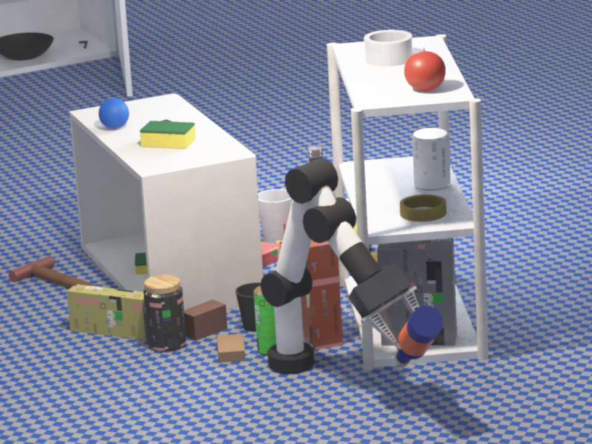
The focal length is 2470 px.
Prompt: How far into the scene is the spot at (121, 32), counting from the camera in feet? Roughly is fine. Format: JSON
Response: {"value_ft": 22}

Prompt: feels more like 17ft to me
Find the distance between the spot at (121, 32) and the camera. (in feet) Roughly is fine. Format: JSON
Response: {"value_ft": 22}

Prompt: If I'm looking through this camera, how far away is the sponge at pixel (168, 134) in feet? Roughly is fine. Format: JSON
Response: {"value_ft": 17}

